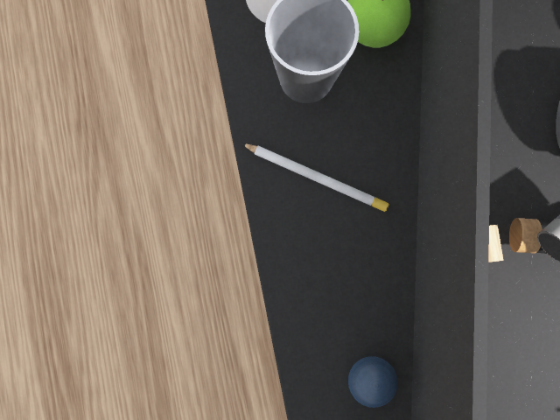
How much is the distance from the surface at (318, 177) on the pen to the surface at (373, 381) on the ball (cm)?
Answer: The segment joining the surface at (318, 177) on the pen and the surface at (373, 381) on the ball has a length of 18.8 cm.
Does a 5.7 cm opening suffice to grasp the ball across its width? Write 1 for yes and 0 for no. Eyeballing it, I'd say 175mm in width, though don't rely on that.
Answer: 1.
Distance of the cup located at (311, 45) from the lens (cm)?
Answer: The camera sees the cup located at (311, 45) at a depth of 55.6 cm.
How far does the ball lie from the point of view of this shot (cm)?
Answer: The range from the camera to the ball is 49.5 cm.
